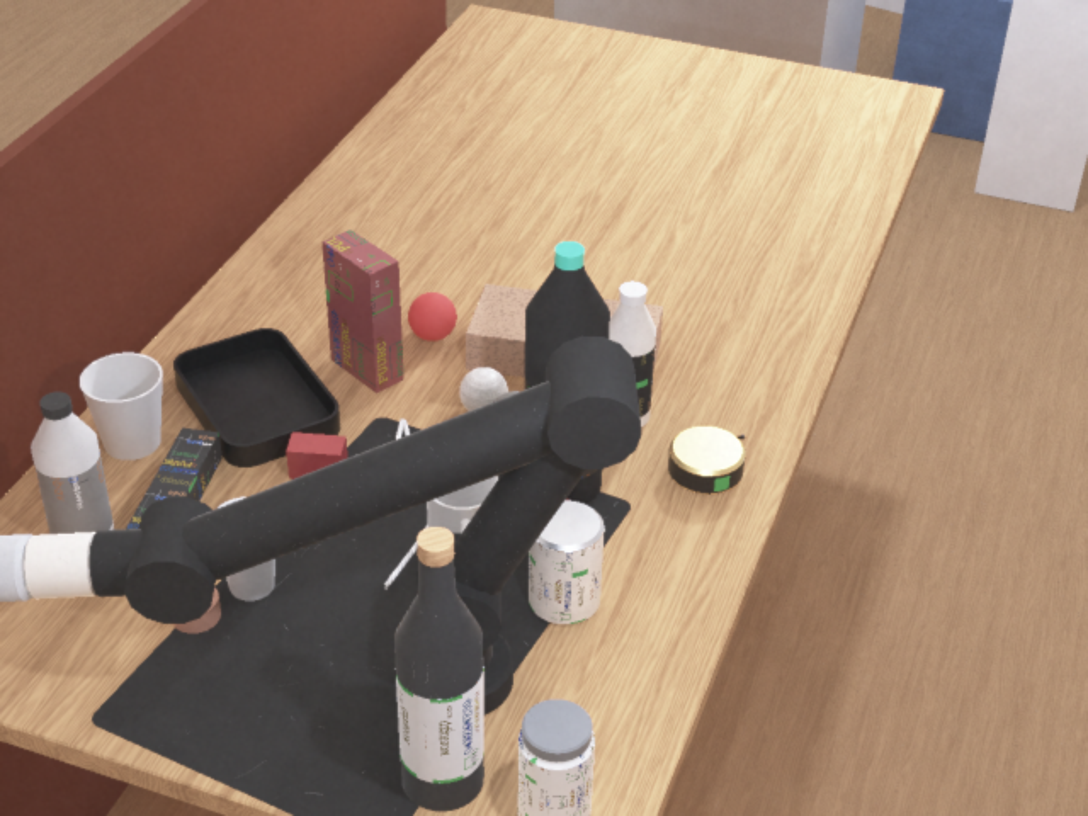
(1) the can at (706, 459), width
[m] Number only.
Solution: 0.08
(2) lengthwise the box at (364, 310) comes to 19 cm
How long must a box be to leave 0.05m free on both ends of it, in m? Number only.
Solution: 0.29
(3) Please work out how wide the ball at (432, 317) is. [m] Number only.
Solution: 0.06
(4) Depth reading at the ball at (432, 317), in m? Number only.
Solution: 2.09
